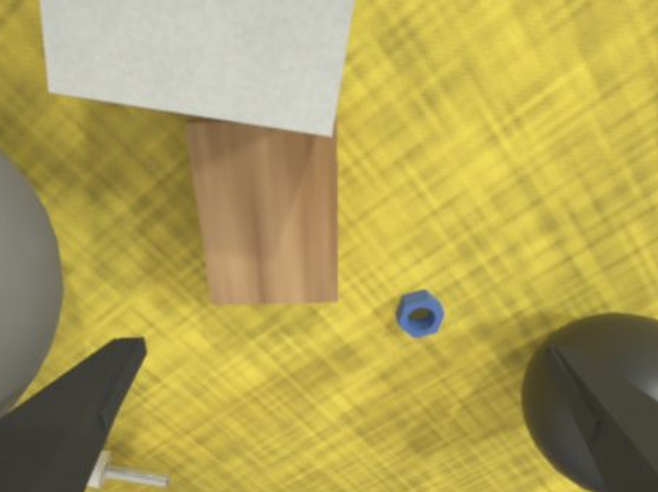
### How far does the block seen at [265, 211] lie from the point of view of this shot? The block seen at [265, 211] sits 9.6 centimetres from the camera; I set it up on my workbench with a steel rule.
9.6 centimetres

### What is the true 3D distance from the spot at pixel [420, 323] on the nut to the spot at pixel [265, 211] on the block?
4.9 centimetres

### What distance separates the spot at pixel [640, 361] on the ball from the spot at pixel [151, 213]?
10.2 centimetres

